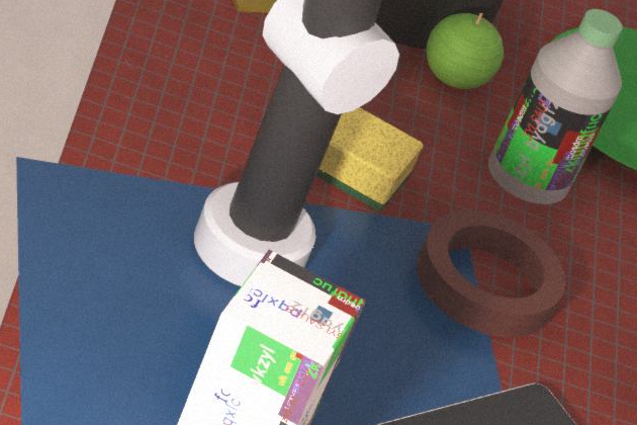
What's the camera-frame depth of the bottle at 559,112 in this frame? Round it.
I'd estimate 1.7 m.
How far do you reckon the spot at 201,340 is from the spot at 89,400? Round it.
I get 0.1 m.
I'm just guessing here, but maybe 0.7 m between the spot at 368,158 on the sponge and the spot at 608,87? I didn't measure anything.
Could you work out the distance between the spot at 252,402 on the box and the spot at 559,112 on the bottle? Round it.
It comes to 0.5 m.
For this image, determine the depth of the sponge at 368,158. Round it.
Maybe 1.7 m.
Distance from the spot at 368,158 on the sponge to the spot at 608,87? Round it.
About 0.2 m, straight-line.
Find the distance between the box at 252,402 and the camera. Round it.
It's roughly 1.3 m from the lens.
